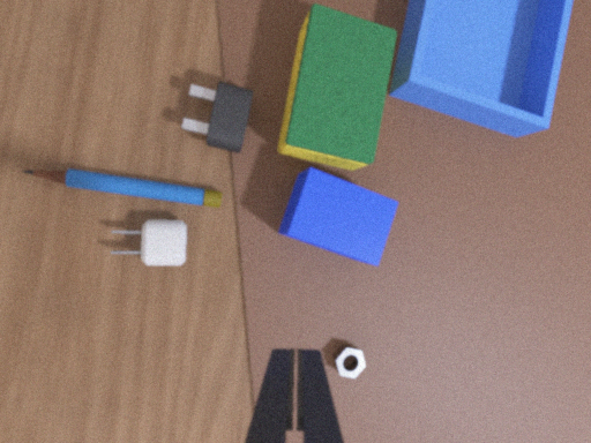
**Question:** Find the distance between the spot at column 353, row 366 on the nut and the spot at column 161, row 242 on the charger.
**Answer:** ~15.9 centimeters

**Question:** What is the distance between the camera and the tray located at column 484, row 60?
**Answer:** ~29.6 centimeters

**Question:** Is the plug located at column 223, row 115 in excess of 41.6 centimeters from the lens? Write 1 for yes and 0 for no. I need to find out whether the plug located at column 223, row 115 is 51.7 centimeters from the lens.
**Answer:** 0

